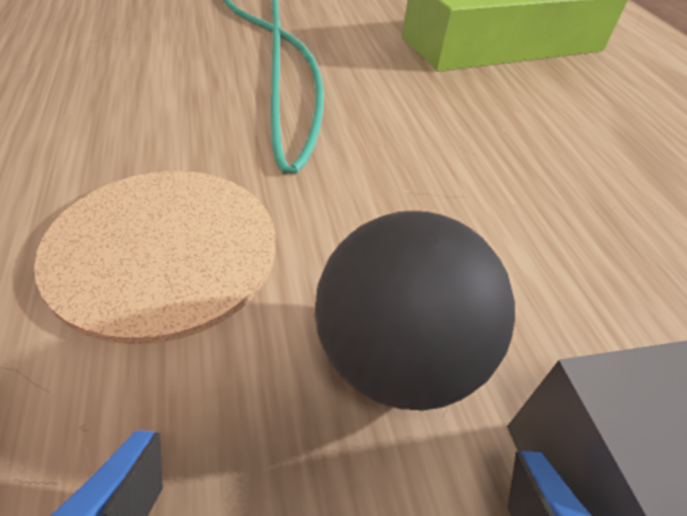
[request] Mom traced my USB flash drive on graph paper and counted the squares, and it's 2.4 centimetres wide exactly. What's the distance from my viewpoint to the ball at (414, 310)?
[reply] 11.3 centimetres.
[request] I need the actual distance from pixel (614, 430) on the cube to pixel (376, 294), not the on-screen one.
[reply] 6.1 centimetres.
